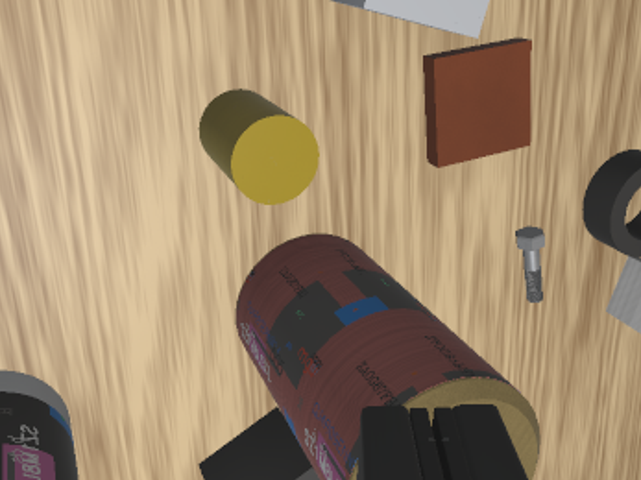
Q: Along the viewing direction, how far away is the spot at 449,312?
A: 36.3 cm
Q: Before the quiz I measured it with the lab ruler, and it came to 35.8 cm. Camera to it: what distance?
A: 35.8 cm
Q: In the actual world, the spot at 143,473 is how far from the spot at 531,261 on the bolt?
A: 19.9 cm
